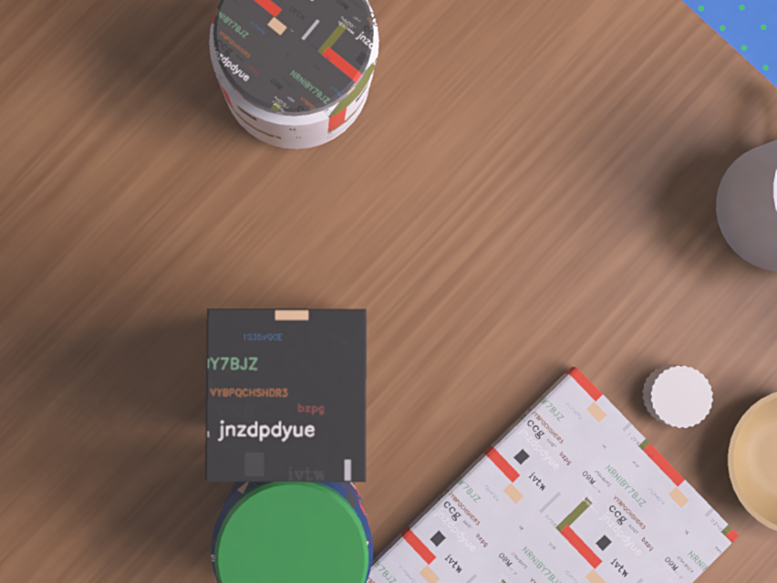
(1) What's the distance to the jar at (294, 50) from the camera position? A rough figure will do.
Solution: Looks like 0.55 m.
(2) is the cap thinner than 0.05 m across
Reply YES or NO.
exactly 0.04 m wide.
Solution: YES.
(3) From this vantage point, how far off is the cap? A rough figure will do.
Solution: 0.68 m.
